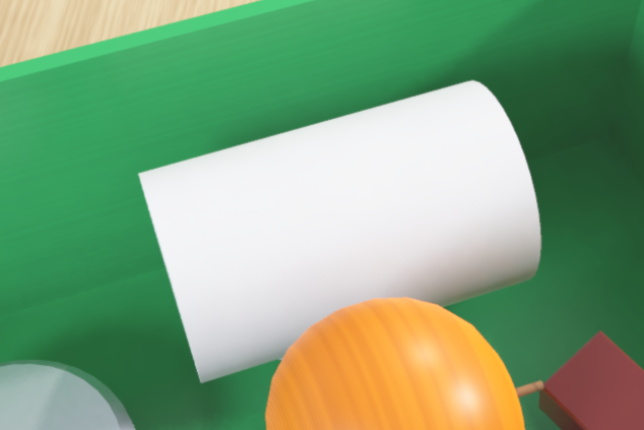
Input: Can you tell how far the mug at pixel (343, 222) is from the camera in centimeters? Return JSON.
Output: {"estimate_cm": 32.6}
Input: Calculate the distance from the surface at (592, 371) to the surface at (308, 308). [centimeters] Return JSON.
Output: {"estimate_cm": 8.6}
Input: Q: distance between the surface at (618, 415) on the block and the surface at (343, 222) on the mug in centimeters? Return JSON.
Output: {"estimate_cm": 9.5}
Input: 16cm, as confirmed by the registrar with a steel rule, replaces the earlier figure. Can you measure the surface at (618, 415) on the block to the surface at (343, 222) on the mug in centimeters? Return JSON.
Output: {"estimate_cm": 16}
